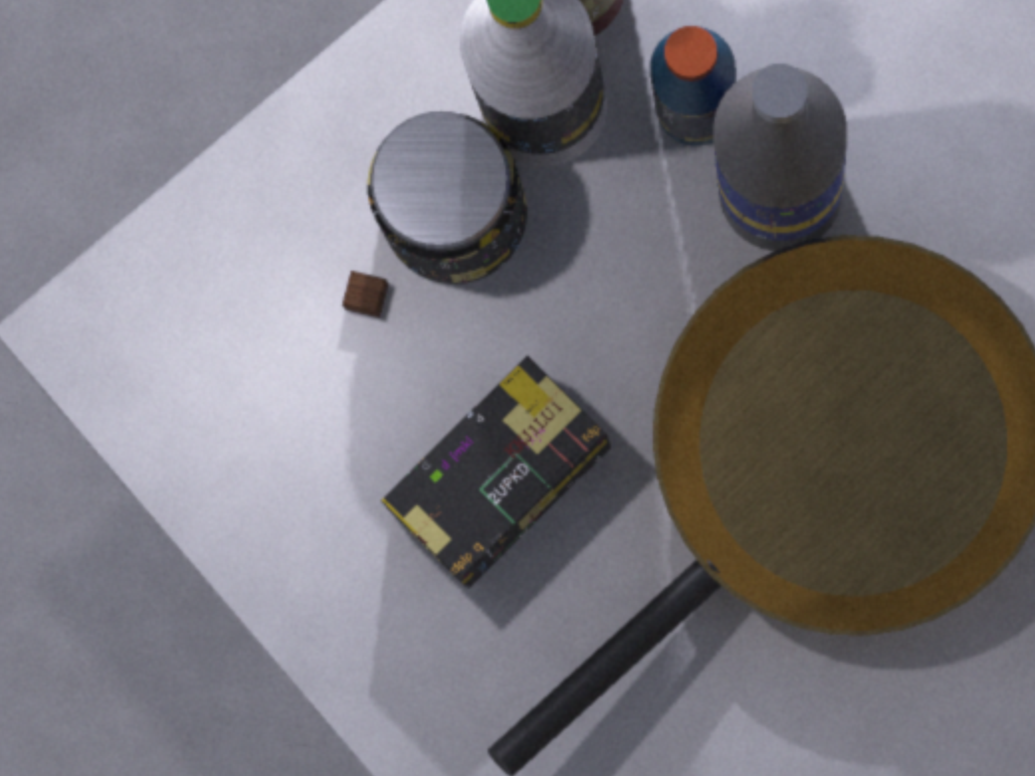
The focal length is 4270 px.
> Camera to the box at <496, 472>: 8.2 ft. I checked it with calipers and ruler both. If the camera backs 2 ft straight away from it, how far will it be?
10.2 ft
